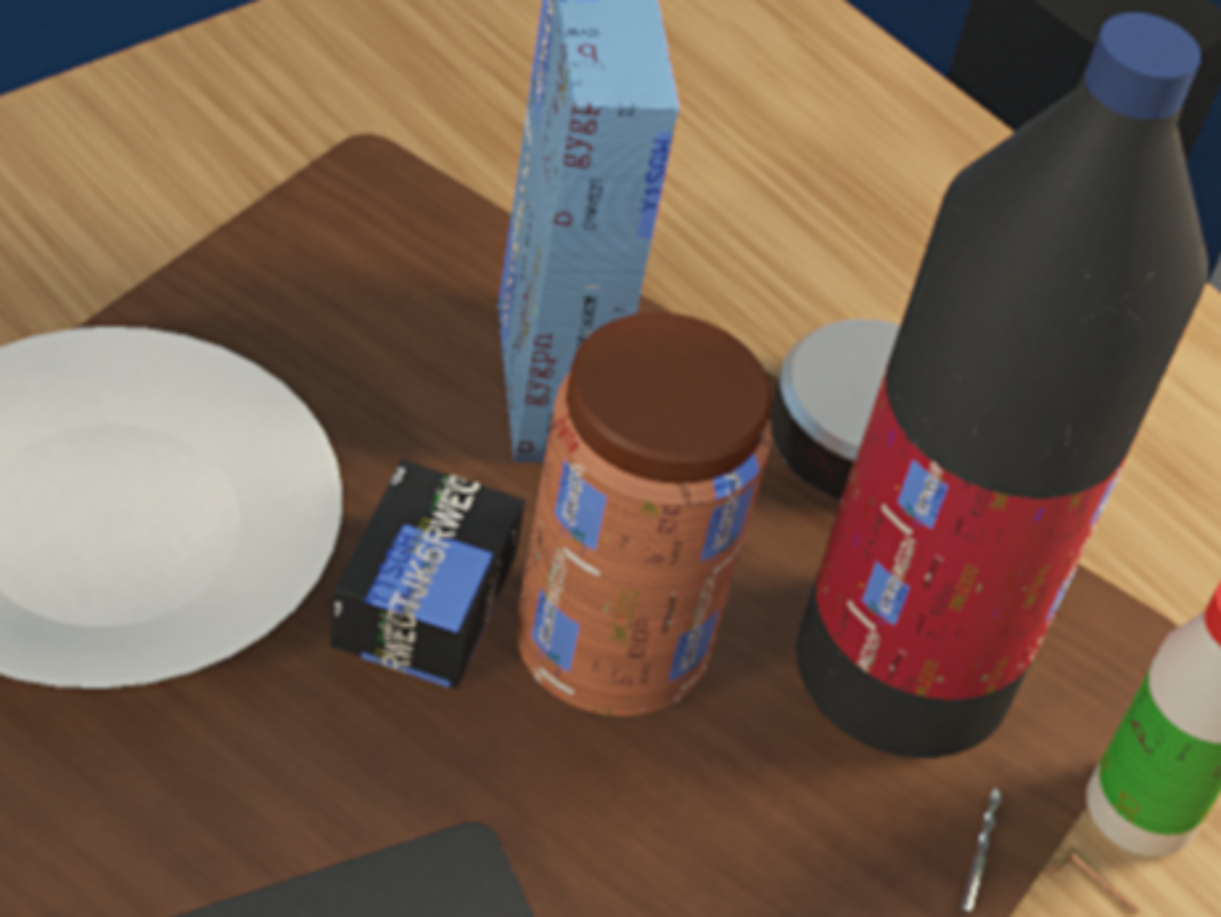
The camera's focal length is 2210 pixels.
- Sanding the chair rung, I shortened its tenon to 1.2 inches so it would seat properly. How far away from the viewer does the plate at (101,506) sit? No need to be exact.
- 34 inches
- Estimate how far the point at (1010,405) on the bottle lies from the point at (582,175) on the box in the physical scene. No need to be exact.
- 7 inches
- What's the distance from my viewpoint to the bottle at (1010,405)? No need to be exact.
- 28 inches
